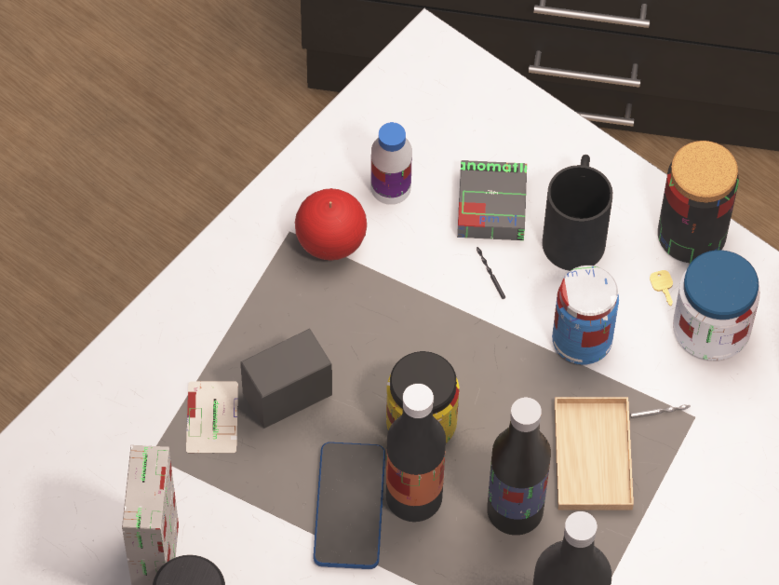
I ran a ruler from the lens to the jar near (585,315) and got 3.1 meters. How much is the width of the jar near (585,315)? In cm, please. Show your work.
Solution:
Distance from the camera = 310.0 cm (your figure)
Opposite edges: (555, 311), (616, 318)
Size in the image = √((616 - 555)² + (318 - 311)²) = 61 px
Focal length ≈ 2940 px
True size = distance from the camera × size in the image / focal length = 310.0 × 61 / 2940 = 6.4 cm
